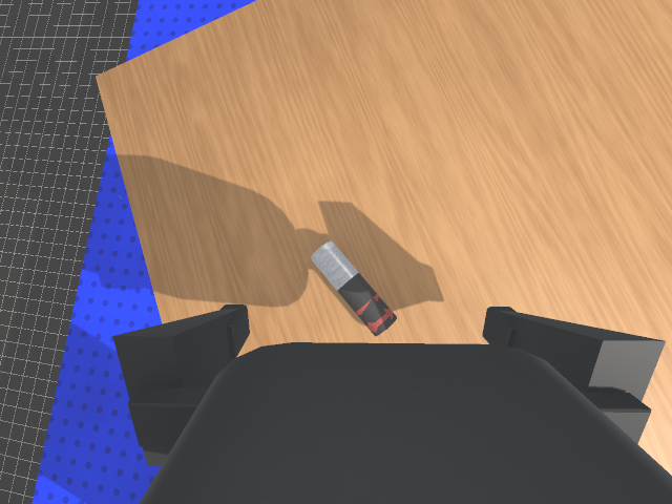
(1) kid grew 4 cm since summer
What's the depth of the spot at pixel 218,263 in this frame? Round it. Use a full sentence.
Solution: The scene depth at the spot at pixel 218,263 is 15 cm.
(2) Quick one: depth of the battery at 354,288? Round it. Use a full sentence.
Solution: In camera coordinates, the battery at 354,288 has a depth of 13 cm.
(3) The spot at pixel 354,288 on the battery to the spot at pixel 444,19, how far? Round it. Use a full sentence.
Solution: The 3D distance between the spot at pixel 354,288 on the battery and the spot at pixel 444,19 comes to 16 cm.
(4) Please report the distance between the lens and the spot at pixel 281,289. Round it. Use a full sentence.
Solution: The spot at pixel 281,289 is at a depth of 15 cm.
